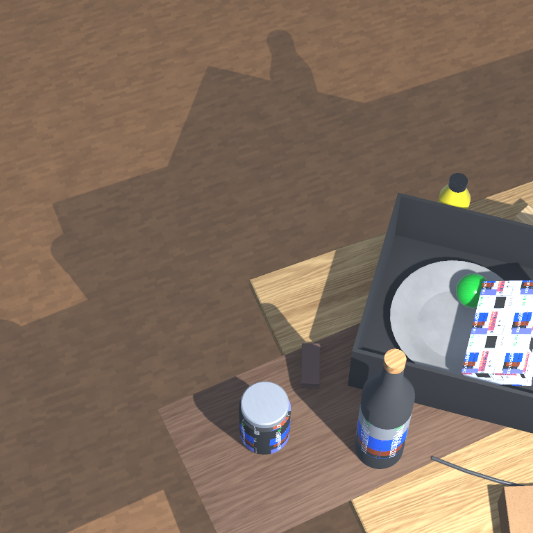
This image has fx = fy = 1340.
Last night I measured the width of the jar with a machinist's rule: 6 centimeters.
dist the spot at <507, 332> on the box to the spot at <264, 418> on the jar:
32 centimeters
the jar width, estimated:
6 centimeters
